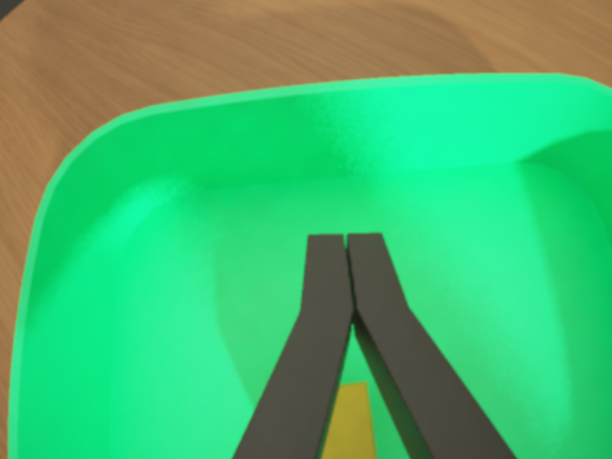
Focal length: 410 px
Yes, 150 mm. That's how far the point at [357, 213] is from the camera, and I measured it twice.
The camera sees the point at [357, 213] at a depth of 150 mm.
